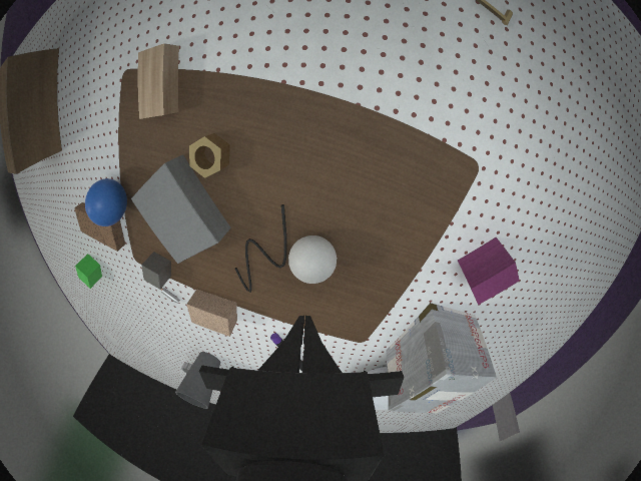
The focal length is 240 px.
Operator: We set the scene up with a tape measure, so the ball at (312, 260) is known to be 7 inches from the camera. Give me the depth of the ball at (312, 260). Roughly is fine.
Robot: 7 inches
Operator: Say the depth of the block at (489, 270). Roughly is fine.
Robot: 7 inches
